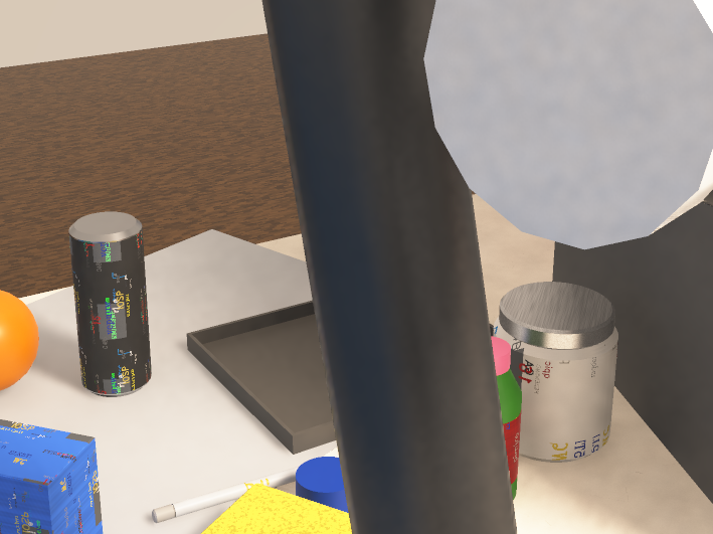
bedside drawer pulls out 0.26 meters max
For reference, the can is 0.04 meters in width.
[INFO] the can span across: 0.04 meters.
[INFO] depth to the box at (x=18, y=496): 0.53 meters.
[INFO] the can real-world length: 0.11 meters.
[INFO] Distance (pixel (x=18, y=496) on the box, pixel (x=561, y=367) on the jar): 0.28 meters.
